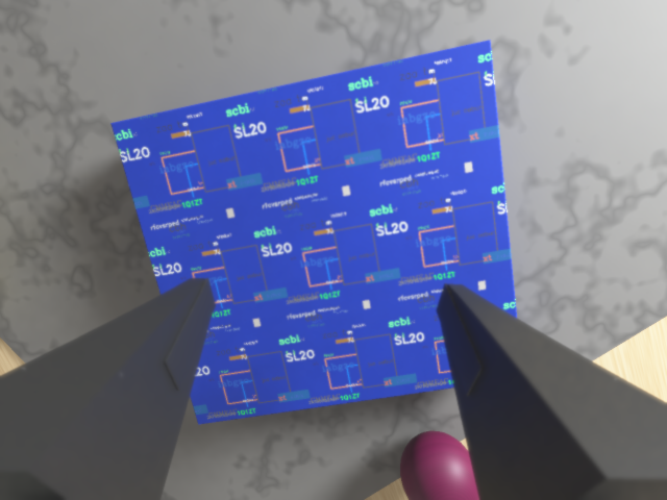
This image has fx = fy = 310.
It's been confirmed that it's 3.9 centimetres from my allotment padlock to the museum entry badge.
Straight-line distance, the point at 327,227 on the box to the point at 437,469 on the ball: 12.7 centimetres.
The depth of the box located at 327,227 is 13.2 centimetres.
